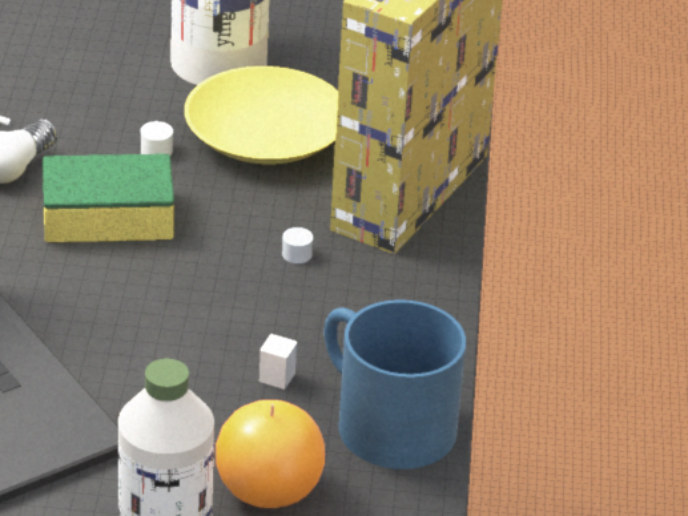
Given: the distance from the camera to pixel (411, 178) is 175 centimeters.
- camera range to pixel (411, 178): 175 centimeters
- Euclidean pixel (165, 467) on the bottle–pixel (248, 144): 44 centimeters
